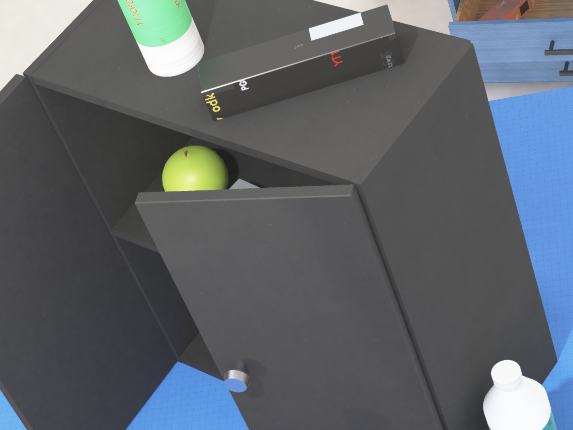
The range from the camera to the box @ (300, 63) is 5.1 ft.
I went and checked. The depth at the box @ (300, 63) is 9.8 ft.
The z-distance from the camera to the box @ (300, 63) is 9.8 ft.
